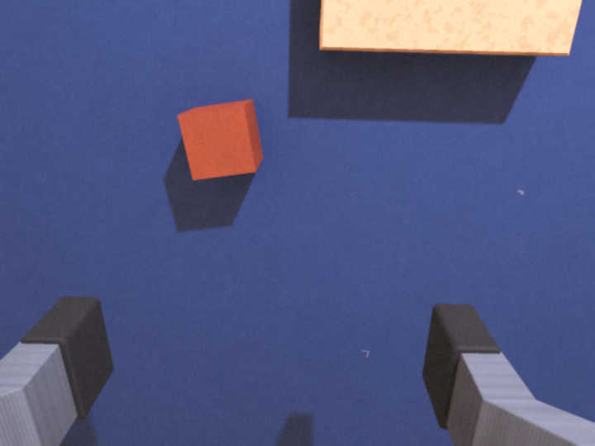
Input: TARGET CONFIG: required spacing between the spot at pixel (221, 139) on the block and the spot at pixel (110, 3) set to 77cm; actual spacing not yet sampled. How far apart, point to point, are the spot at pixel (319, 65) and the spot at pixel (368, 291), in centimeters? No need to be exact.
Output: 10cm
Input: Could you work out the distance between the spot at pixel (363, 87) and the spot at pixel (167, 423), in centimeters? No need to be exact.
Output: 19cm
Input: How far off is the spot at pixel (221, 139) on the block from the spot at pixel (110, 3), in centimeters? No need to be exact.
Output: 6cm
